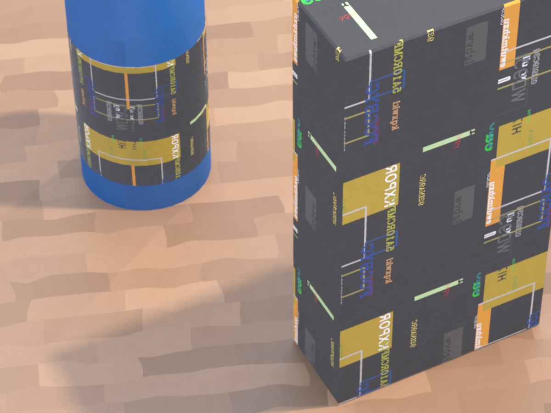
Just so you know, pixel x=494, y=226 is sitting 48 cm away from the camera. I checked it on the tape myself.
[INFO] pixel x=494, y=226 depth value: 48 cm
